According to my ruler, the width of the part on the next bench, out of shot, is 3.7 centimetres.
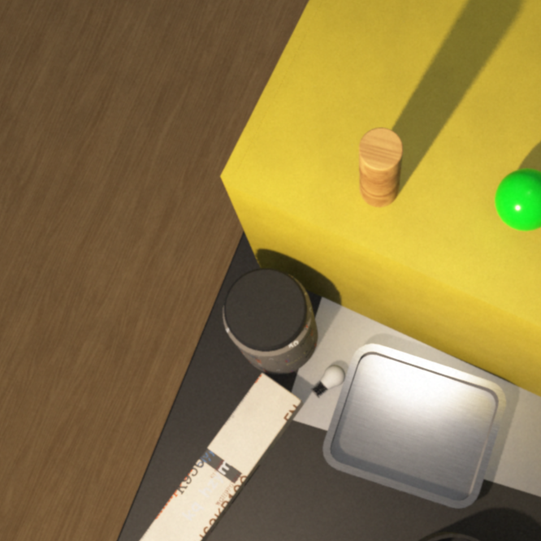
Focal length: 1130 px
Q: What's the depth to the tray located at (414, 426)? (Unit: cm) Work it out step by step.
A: True size ≈ 14.7 cm
Opposite edges: (338, 401), (491, 451)
Size in pixels = sqrt((491 - 338)^2 + (451 - 401)^2) = 161 px
Distance = focal length * true size / size in pixels = 1130 * 14.7 / 161 = 103.2 cm
